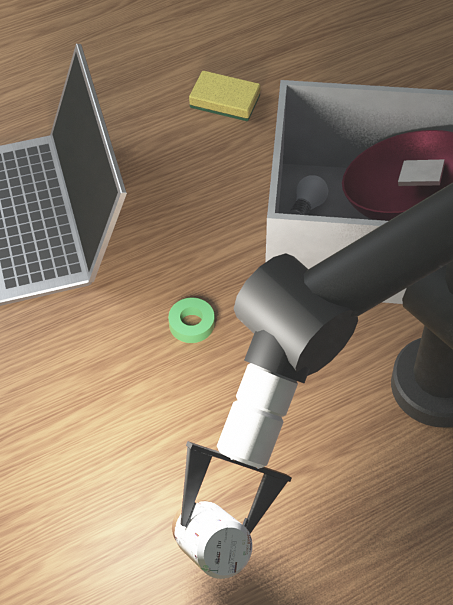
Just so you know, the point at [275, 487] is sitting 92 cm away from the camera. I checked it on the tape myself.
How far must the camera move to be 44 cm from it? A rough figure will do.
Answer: 48 cm
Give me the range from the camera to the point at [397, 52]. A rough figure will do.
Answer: Approx. 135 cm
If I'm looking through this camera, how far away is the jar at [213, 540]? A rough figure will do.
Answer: Approx. 87 cm
